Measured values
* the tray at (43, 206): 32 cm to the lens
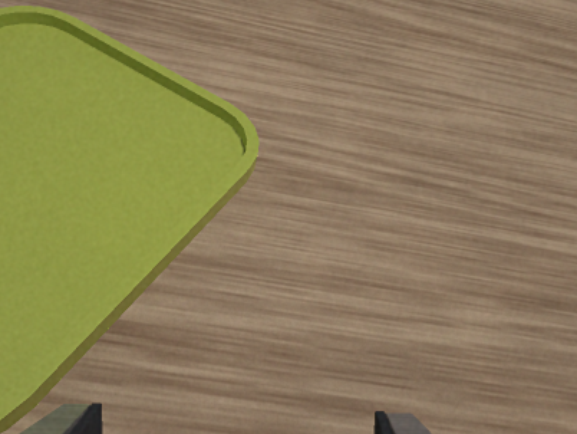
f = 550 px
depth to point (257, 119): 41.4 cm
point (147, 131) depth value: 37.6 cm
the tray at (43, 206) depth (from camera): 32 cm
